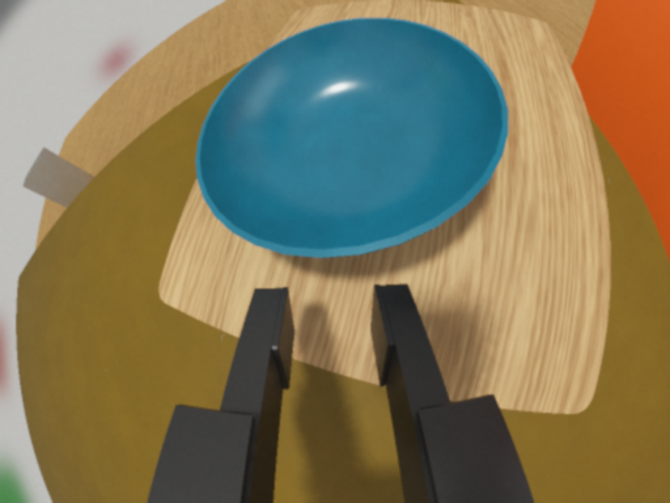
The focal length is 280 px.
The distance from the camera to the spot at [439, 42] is 12.3 cm.
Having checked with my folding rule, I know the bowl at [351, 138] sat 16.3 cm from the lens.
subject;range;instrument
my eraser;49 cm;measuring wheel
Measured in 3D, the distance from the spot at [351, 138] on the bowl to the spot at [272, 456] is 16.6 cm.
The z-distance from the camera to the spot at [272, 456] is 6.1 cm.
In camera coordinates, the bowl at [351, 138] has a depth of 16.3 cm.
